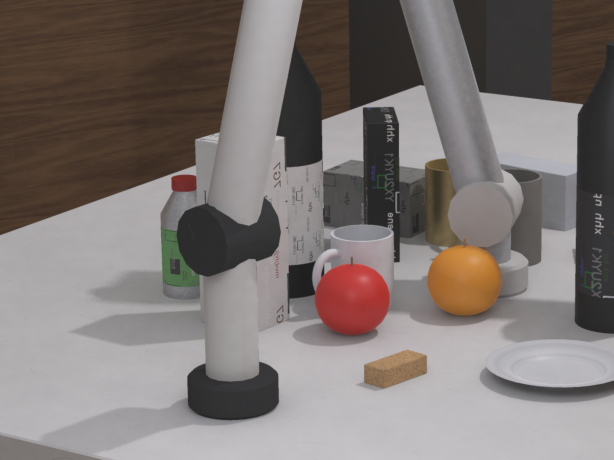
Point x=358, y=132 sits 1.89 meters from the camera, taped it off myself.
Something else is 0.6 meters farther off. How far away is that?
2.49 meters
